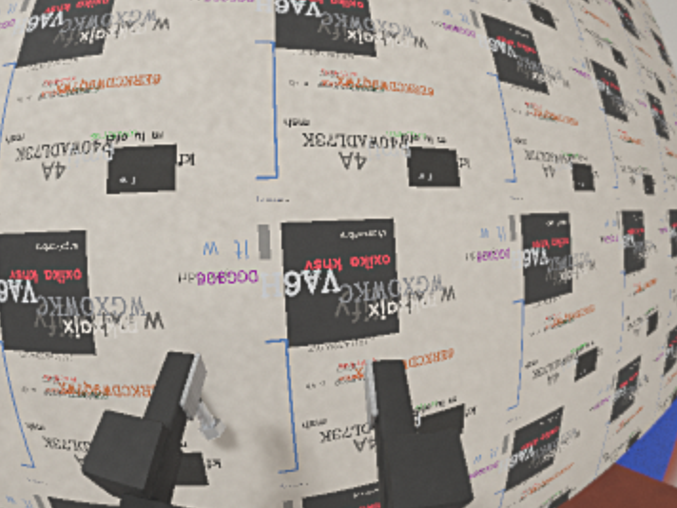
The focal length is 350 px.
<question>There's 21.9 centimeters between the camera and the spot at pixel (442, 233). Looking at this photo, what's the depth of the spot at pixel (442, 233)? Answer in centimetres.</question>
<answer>21.9</answer>
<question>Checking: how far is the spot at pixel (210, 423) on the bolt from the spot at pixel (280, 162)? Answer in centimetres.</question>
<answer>14.8</answer>
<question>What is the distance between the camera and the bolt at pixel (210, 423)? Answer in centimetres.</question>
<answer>16.7</answer>
